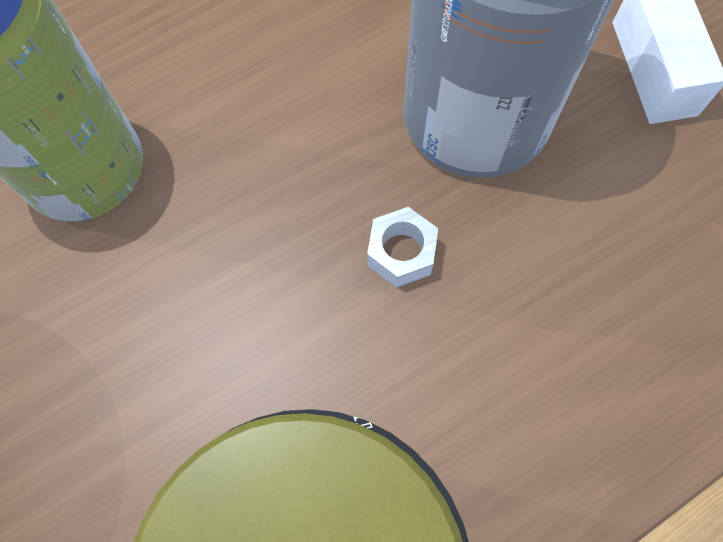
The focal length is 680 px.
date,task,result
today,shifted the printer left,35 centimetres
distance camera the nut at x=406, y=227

about 34 centimetres

